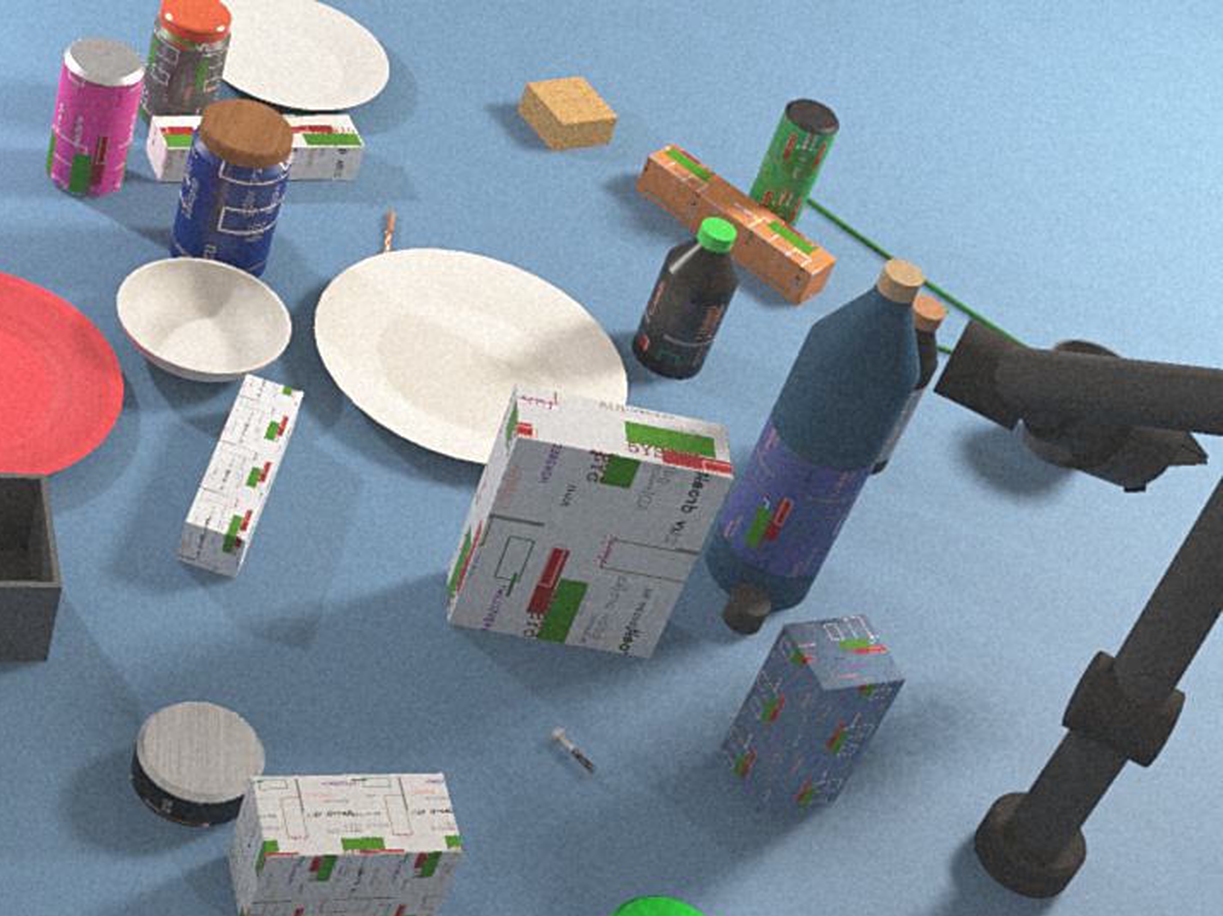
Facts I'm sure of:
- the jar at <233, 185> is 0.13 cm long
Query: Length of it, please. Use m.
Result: Roughly 0.13 m. The 0.13 cm figure must have the wrong number or unit.
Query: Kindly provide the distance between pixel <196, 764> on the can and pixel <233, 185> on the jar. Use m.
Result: approx. 0.54 m
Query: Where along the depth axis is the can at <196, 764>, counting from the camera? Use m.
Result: approx. 1.51 m
